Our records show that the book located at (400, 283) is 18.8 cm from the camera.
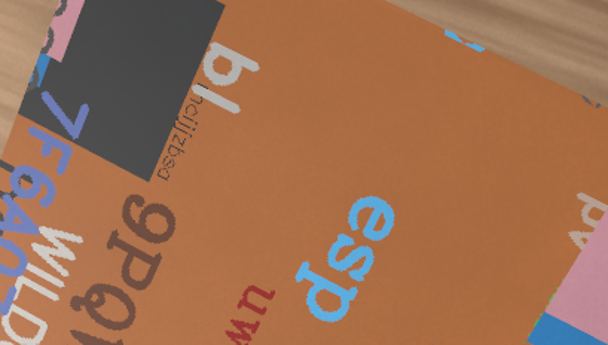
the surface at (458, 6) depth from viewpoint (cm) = 20.3
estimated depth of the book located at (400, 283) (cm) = 18.8
